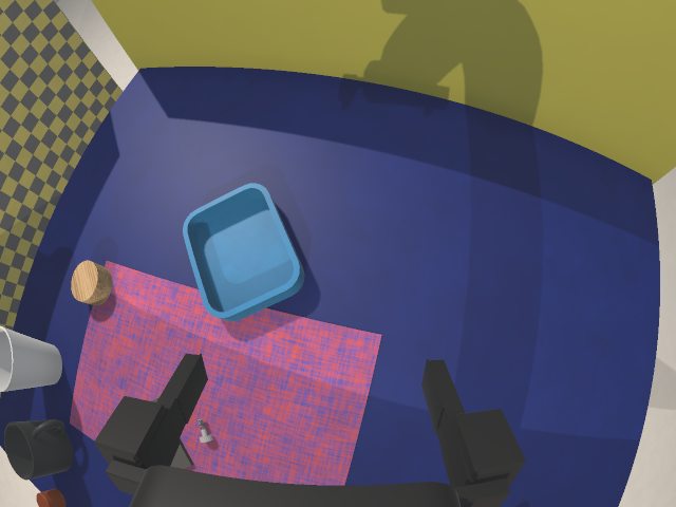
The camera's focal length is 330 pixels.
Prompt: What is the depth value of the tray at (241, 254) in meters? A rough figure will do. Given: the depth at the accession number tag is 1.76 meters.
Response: 0.37 meters

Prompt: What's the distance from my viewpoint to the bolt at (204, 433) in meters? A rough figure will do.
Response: 0.3 meters

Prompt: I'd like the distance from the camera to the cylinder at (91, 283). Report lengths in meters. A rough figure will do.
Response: 0.34 meters

